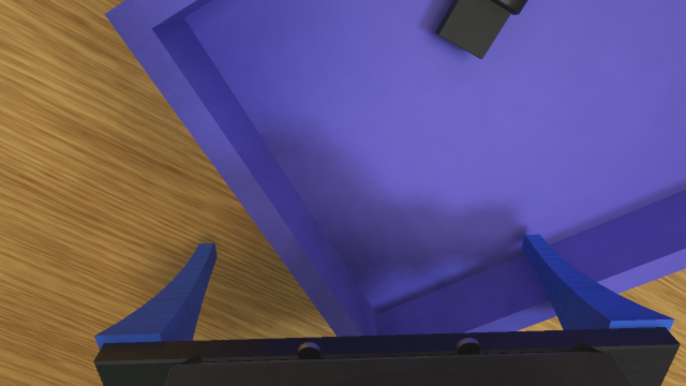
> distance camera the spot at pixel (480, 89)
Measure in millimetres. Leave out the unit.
131
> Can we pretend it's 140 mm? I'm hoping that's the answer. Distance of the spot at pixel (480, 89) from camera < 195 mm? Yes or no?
Yes
